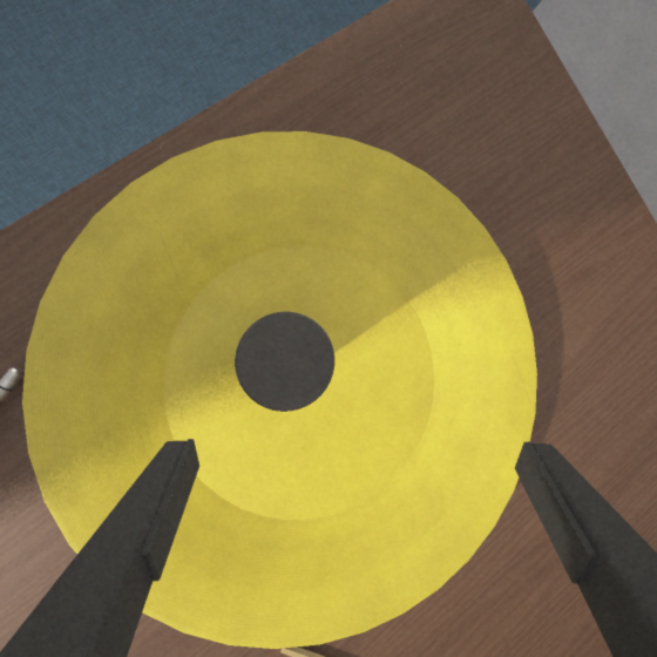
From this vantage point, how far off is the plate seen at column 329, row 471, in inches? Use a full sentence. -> The camera sees the plate seen at column 329, row 471 at a depth of 8.4in.
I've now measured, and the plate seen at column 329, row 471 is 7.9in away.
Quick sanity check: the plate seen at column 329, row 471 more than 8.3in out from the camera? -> no
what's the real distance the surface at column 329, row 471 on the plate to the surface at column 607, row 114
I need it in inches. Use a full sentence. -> The 3D distance between the surface at column 329, row 471 on the plate and the surface at column 607, row 114 comes to 21in.
